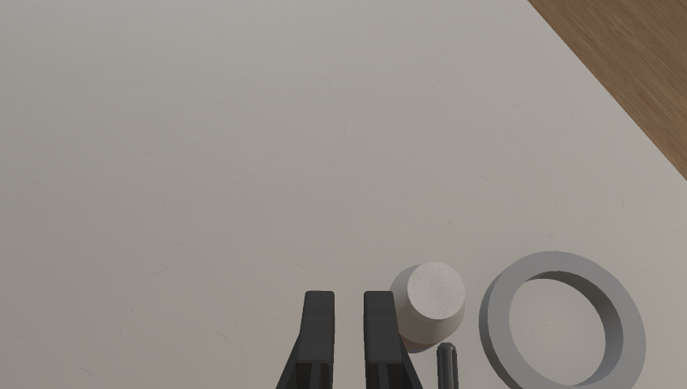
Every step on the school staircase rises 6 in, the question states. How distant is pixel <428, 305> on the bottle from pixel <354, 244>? Around 5.2 in.
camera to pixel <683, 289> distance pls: Around 13.9 in.
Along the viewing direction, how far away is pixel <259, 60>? Around 17.3 in.
